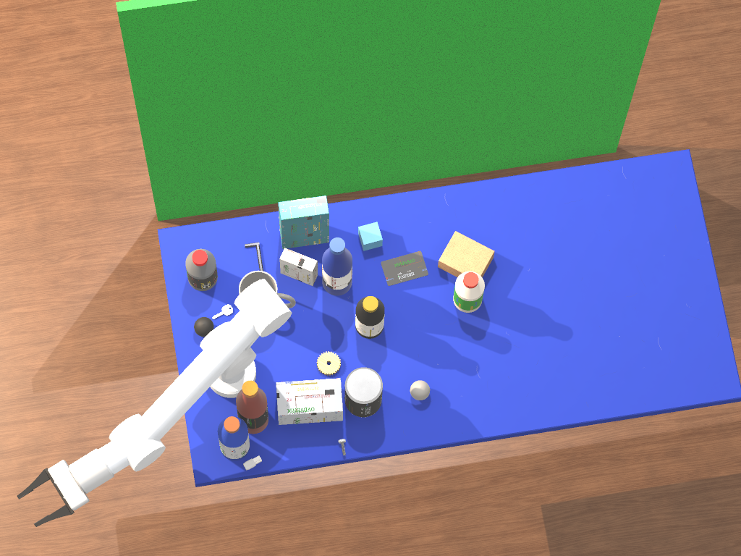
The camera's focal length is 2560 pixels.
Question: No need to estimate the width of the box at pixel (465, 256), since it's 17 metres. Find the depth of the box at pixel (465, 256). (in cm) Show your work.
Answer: 17 metres can't be right, so I'll go by the picture.
Actual size ~ 9.2 cm
Edge pixels: (445, 248), (486, 269)
Size in the image = sqrt((486 - 445)**2 + (269 - 248)**2) = 46 px
Distance from the camera = focal length * actual size / size in the image = 2560 * 9.2 / 46 = 512.0 cm
